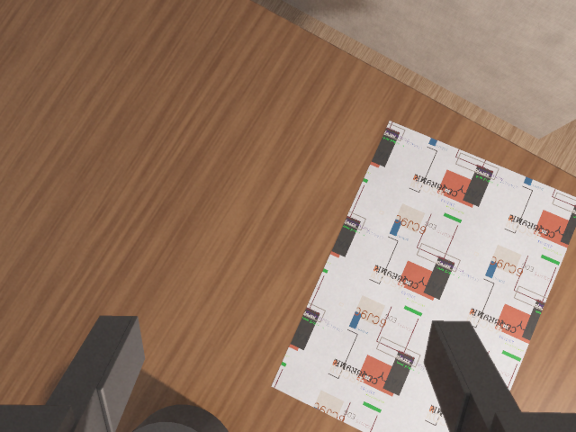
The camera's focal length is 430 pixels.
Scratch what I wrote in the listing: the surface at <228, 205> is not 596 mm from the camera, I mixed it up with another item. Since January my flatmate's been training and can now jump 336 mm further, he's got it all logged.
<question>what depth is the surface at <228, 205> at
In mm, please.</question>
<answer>452 mm.</answer>
